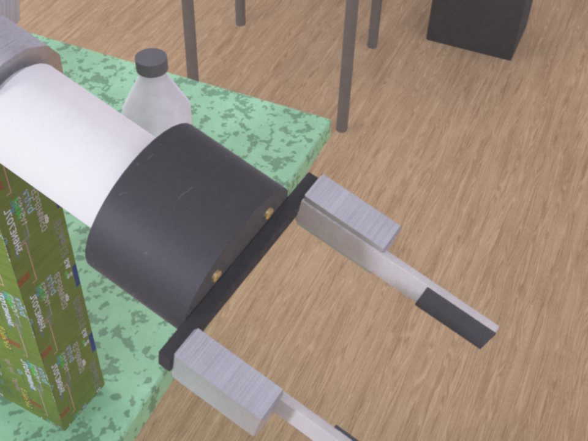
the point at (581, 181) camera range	193cm
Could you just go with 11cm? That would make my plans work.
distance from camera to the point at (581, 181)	193cm
